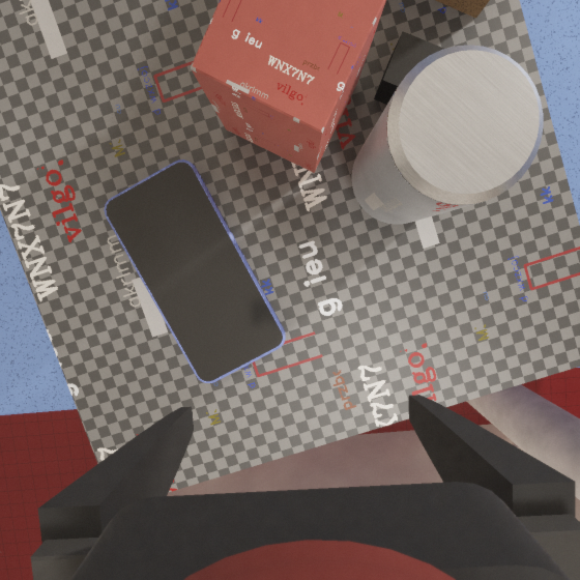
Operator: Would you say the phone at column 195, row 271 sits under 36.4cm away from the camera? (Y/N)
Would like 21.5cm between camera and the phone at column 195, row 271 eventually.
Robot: Y
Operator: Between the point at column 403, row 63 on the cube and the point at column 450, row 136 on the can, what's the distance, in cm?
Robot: 11.5
